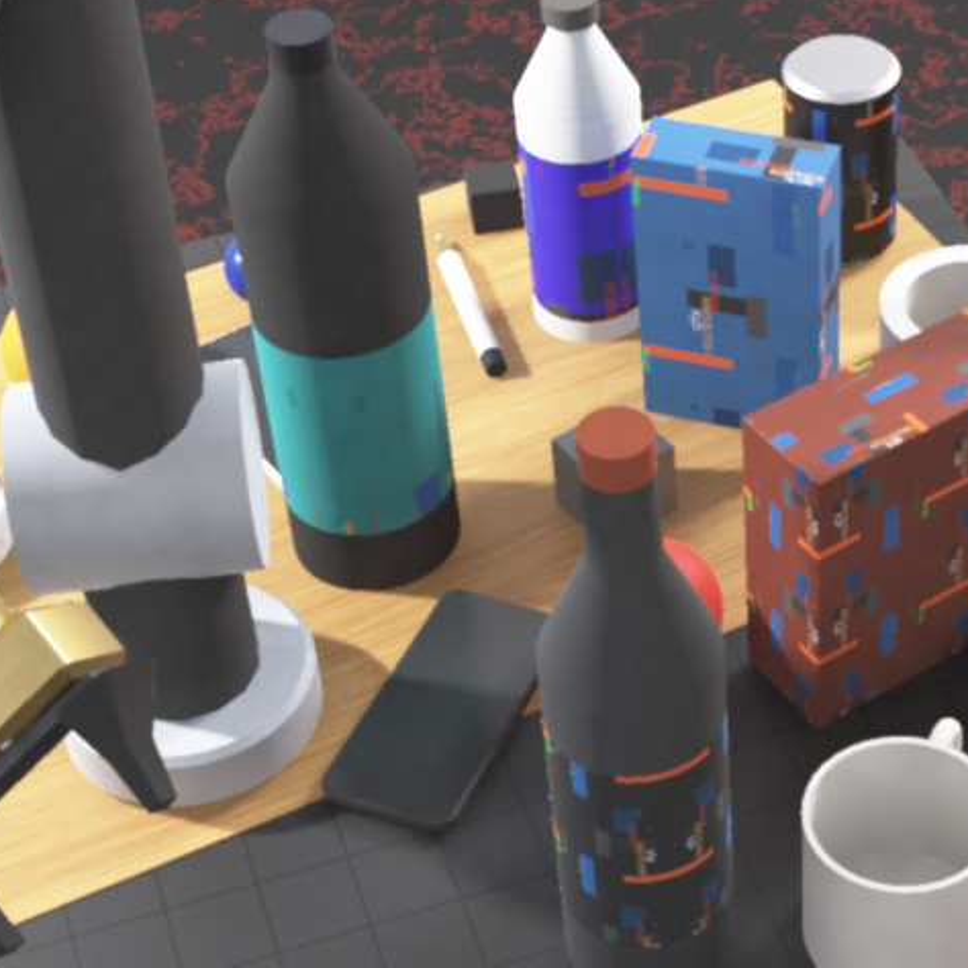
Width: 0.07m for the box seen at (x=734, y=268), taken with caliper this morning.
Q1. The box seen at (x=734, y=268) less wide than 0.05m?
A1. no

